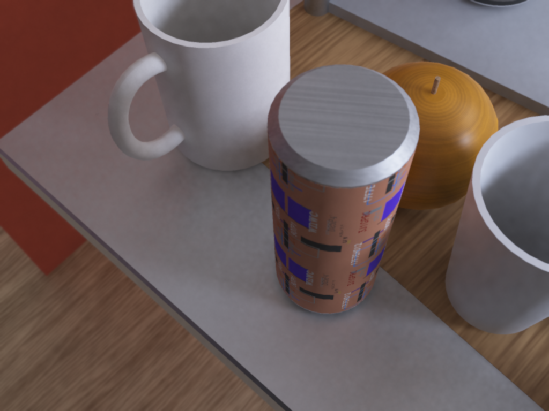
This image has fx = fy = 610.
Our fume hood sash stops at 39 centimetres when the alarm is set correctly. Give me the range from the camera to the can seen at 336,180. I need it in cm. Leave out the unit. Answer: 20.1
